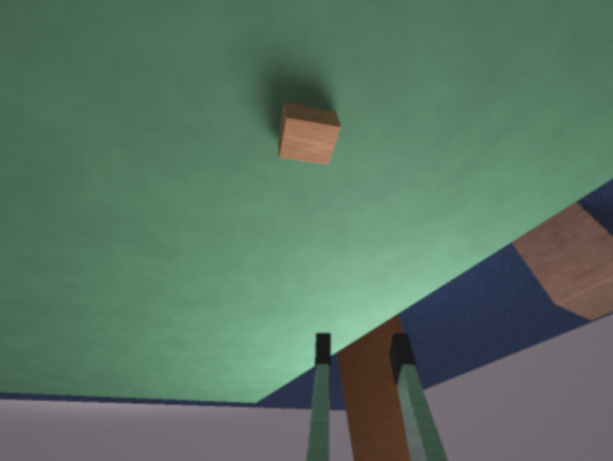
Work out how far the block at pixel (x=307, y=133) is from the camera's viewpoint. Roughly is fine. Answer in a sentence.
The scene depth at the block at pixel (x=307, y=133) is 12 in.
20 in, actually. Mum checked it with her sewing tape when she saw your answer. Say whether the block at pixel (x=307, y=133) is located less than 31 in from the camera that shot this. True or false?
True
